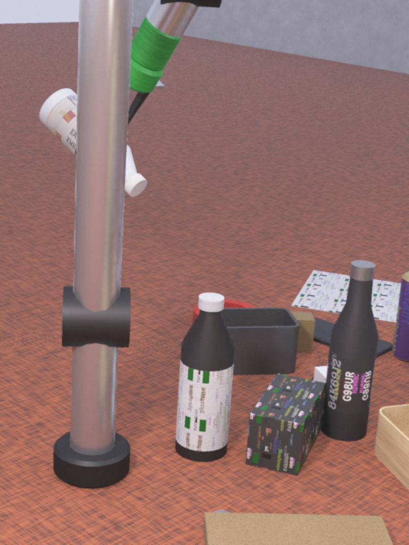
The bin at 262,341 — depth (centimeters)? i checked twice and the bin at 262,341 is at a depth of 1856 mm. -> 185.6
